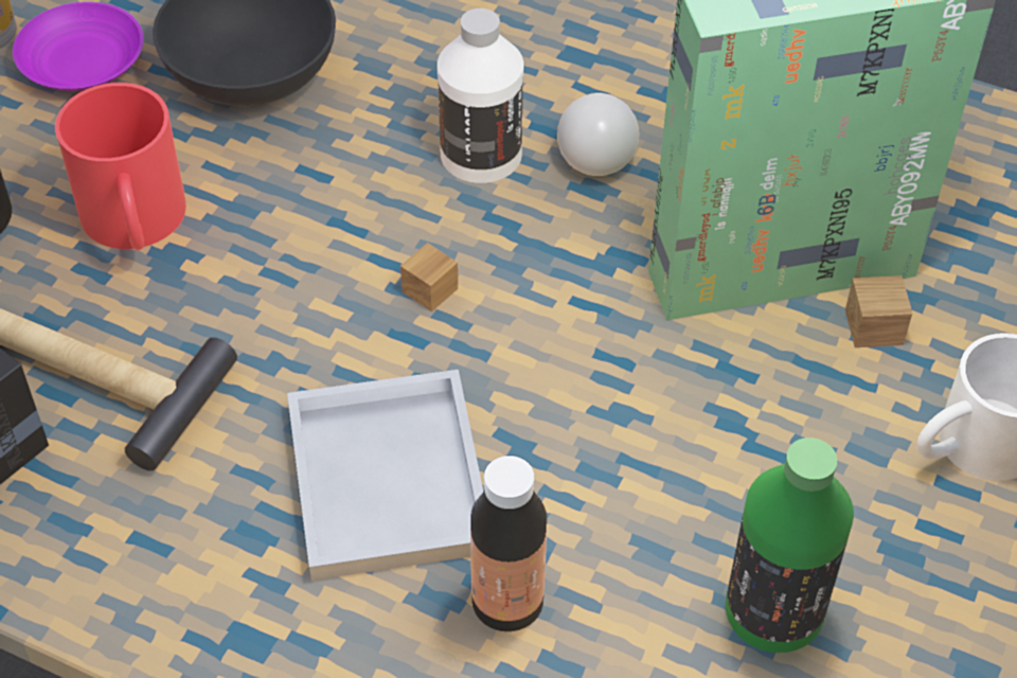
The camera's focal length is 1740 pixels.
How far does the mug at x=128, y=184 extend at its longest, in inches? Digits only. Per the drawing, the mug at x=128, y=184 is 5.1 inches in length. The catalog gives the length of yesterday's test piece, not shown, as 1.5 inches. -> 5.1
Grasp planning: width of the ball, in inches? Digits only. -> 2.5
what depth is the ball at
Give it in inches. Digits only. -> 54.2
